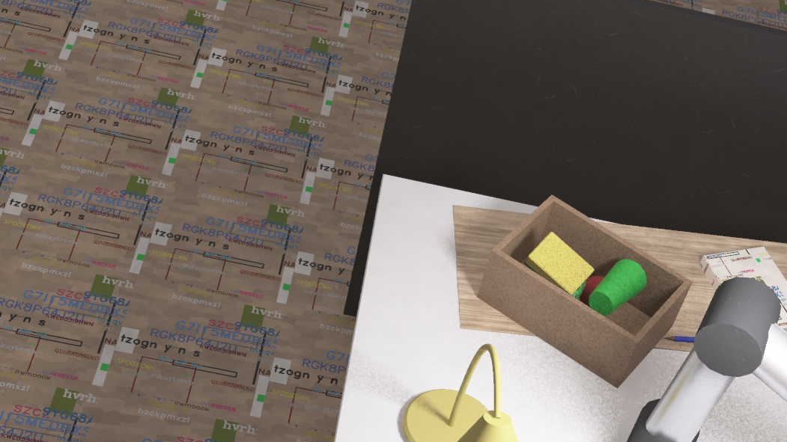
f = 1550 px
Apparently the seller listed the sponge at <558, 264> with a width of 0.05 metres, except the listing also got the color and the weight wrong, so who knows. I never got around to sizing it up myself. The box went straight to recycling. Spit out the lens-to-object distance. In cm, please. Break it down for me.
Real span ≈ 7.2 cm
Endpoints: (546, 279), (573, 249)
Span in pixels = √((573 - 546)² + (279 - 249)²) = 40 px
Distance = focal length × real span / span in pixels = 1550 × 7.2 / 40 = 279.0 cm
